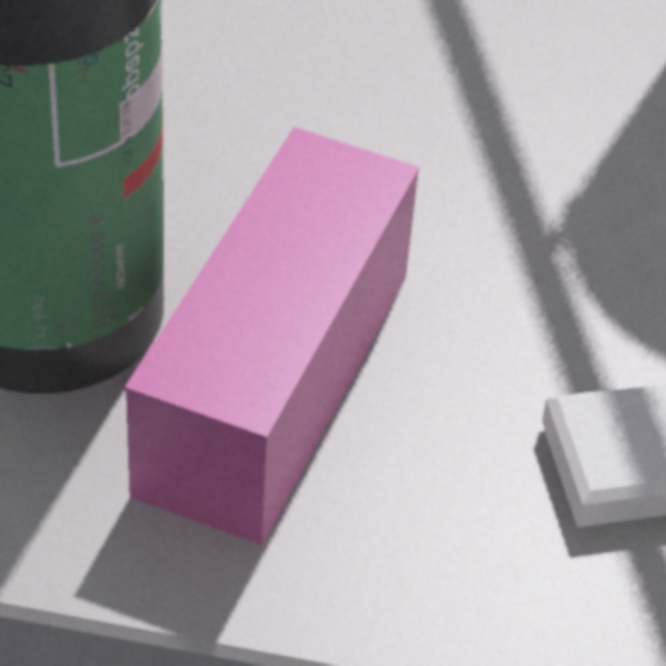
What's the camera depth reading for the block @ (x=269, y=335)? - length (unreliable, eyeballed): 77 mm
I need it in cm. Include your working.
Physical span ≈ 9.3 cm
Endpoints: (169, 511), (364, 150)
Apparent span = √((364 - 169)² + (511 - 150)²) = 410 px
Focal length ≈ 2020 px
Depth = focal length × physical span / apparent span = 2020 × 9.3 / 410 = 45.8 cm
